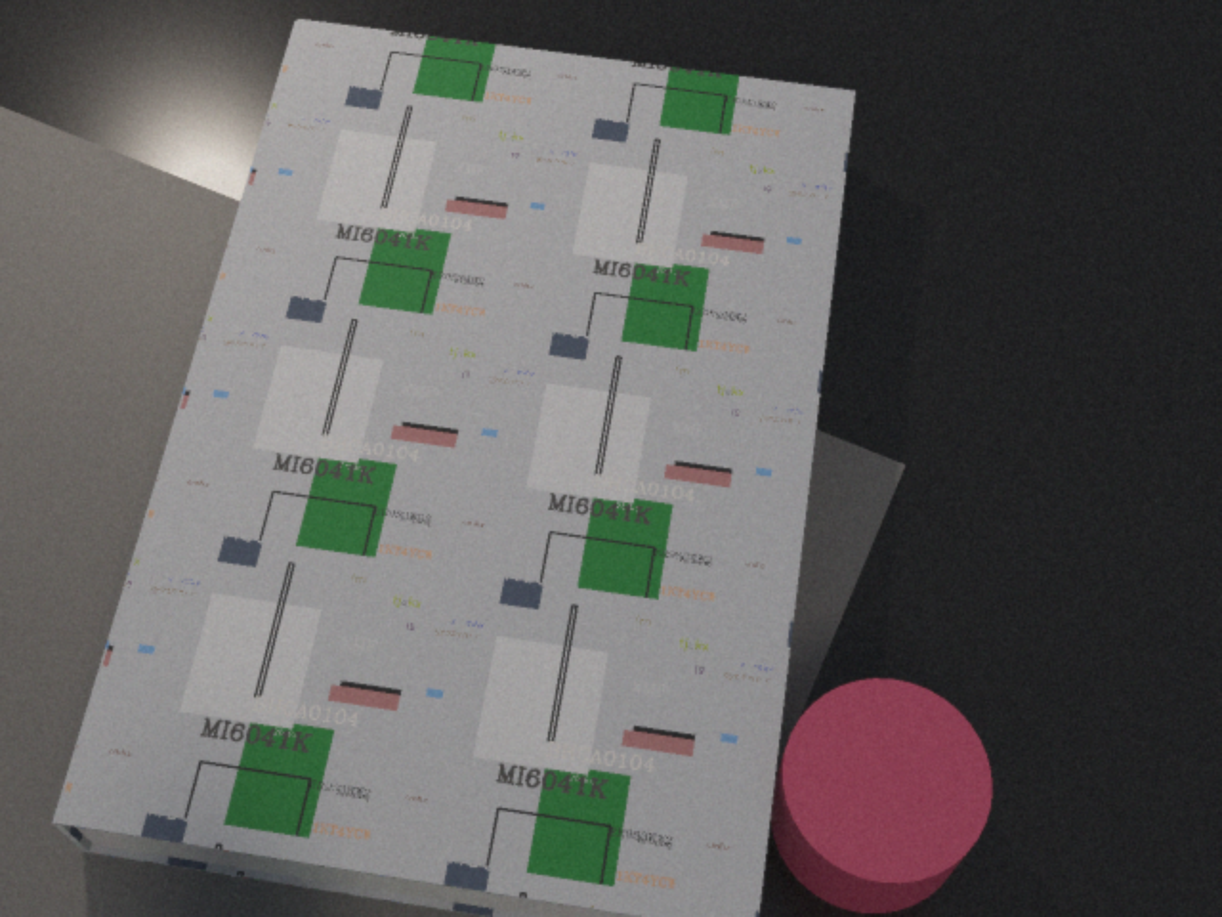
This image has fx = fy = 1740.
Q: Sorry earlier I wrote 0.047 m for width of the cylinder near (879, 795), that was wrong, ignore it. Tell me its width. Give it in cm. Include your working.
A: Distance from the camera ≈ 41.4 cm
Opposite edges: (792, 731), (962, 858)
Size in the image = √((962 − 792)² + (858 − 731)²) = 212 px
Physical size = distance from the camera × size in the image / focal length = 41.4 × 212 / 1740 = 5.0 cm
